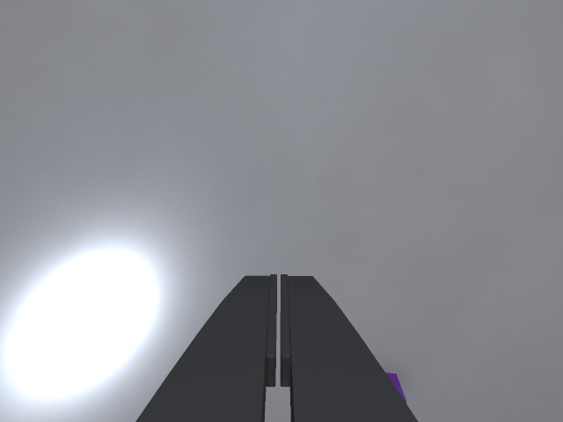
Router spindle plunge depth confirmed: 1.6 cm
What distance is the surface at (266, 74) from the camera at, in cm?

11.1

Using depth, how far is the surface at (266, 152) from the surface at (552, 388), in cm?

13.7

